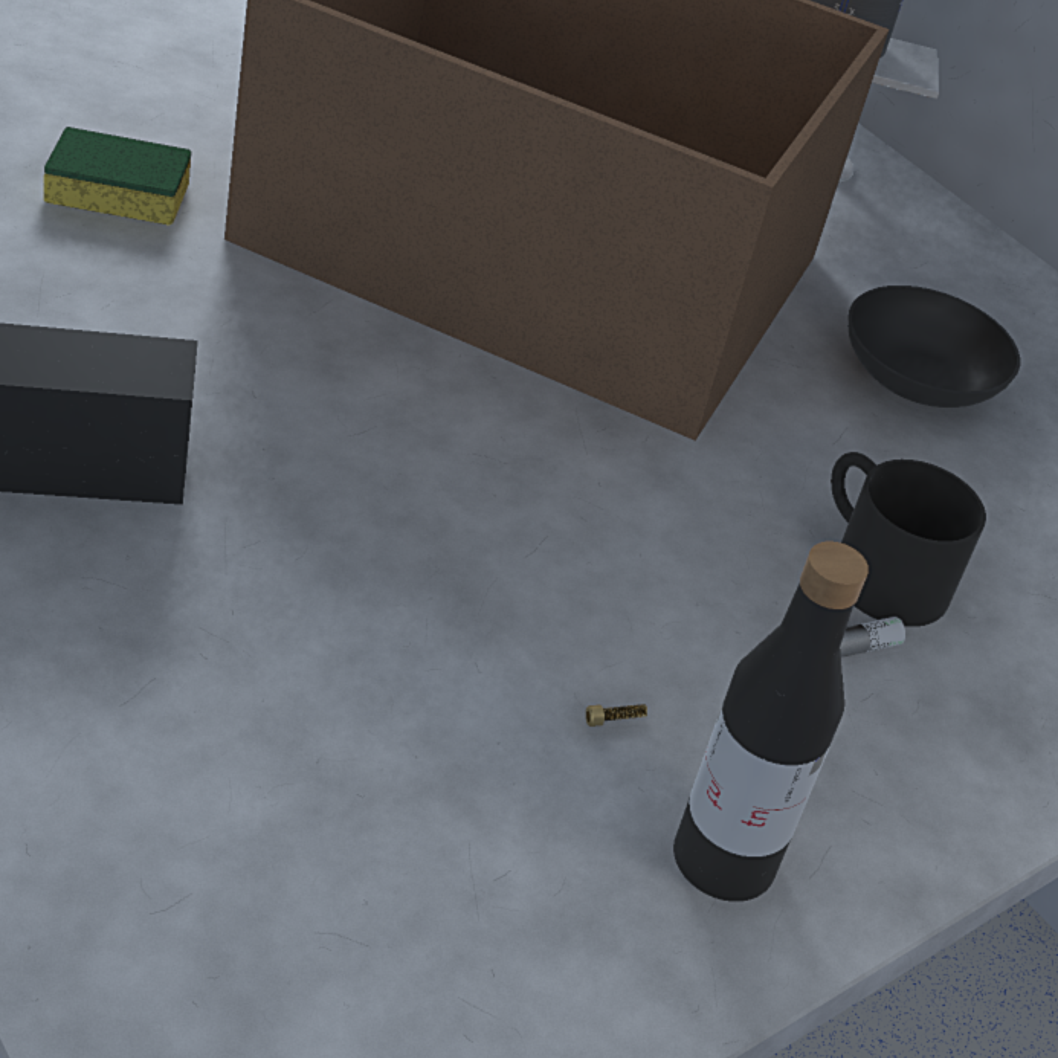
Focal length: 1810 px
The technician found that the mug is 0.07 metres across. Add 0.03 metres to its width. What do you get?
0.1 metres

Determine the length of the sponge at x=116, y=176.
0.09 metres

